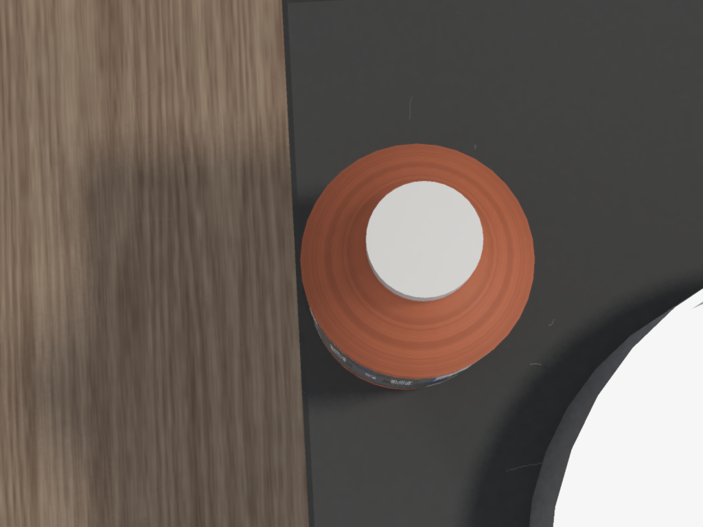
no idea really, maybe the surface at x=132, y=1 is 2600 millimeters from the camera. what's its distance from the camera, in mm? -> approx. 1520 millimeters
